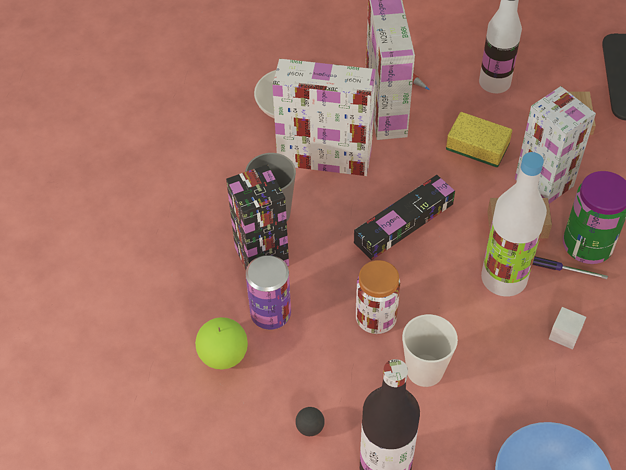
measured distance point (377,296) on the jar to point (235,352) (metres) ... 0.23
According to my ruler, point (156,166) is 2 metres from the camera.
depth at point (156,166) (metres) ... 2
